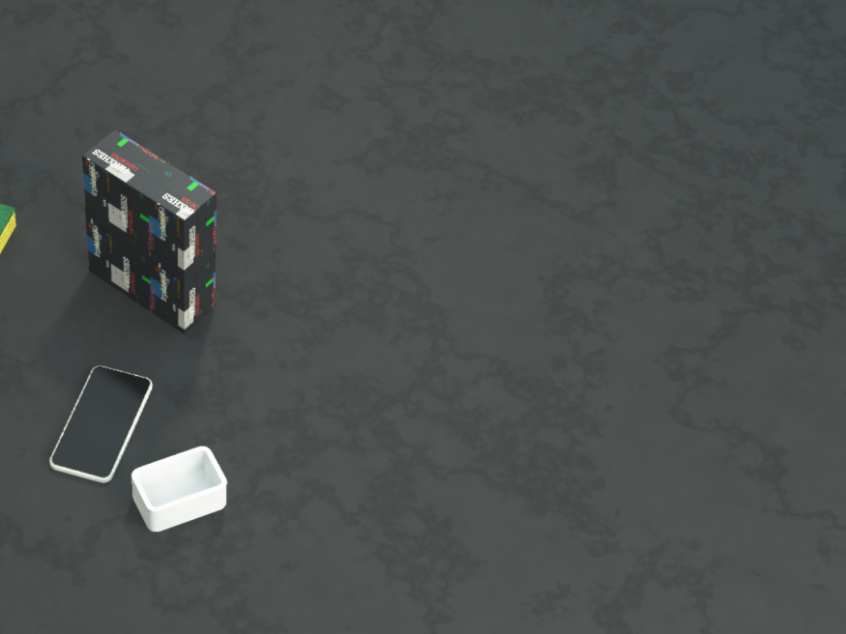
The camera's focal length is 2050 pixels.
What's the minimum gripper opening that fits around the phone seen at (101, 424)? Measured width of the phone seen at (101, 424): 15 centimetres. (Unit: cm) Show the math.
True size = 15.0 cm (given)
No estimate is needed, so the answer is 15.0 cm.
